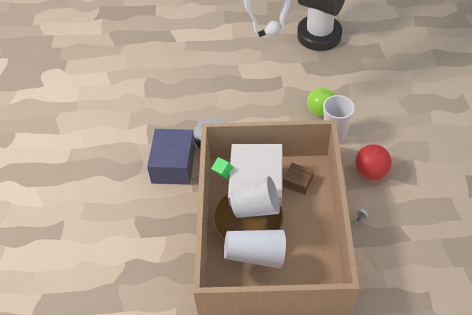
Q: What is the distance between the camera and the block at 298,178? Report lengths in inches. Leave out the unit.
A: 53.5
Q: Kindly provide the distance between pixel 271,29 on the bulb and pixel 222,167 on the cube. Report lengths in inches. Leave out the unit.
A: 12.6
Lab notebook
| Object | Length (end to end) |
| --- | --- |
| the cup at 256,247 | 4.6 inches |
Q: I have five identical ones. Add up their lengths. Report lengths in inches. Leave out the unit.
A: 23
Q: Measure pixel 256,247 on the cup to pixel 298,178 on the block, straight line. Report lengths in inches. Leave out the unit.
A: 9.5
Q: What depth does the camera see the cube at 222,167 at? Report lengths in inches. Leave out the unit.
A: 50.5
